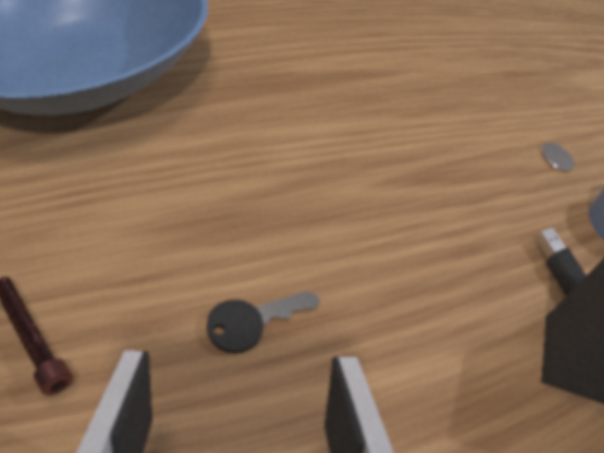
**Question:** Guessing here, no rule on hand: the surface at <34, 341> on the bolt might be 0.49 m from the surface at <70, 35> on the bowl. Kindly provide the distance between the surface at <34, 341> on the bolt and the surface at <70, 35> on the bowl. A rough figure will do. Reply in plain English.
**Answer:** About 0.2 m apart.

